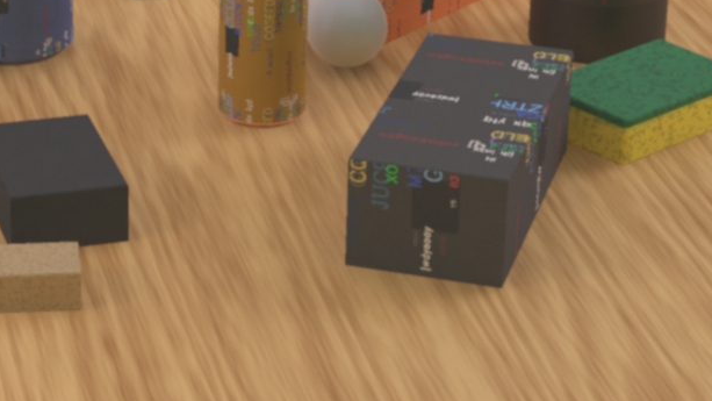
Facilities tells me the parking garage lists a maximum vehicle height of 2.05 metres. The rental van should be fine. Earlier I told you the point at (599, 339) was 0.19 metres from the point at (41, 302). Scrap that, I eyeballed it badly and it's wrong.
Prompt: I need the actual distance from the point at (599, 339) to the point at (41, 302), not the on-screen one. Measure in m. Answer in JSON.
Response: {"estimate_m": 0.29}

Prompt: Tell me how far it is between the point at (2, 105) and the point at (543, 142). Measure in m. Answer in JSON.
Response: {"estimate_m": 0.34}

